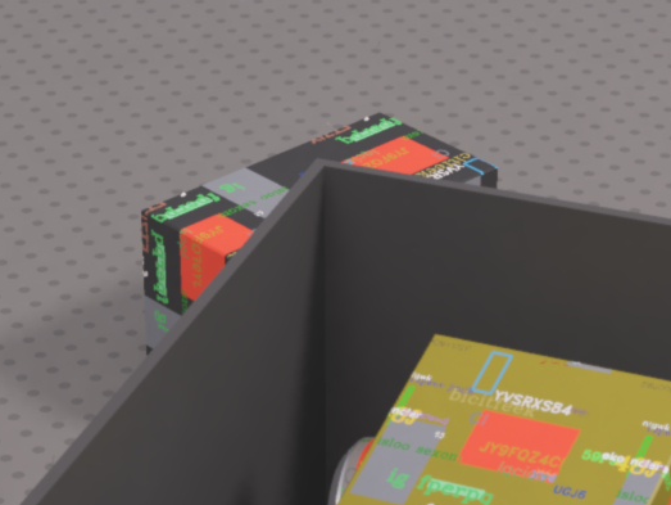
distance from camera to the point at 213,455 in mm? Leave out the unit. 903
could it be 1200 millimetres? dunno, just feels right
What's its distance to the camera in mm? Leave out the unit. 903
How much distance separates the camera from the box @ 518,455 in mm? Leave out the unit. 866
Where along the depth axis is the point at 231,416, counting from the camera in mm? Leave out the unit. 912
